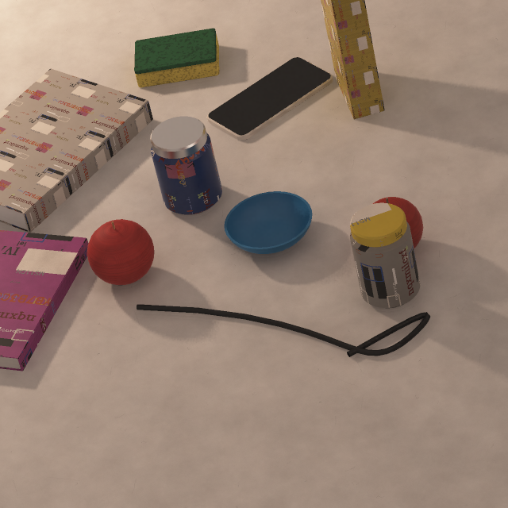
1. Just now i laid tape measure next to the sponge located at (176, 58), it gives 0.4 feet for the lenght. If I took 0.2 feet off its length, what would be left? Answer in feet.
0.2
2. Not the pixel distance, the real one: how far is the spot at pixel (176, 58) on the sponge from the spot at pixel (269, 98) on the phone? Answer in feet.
0.5
